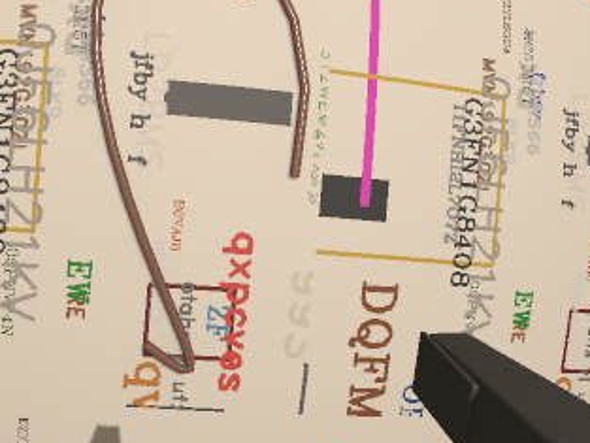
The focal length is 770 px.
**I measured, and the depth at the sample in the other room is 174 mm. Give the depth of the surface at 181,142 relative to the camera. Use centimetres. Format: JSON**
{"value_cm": 36.4}

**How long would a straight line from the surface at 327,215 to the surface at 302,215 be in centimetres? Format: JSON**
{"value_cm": 1.3}

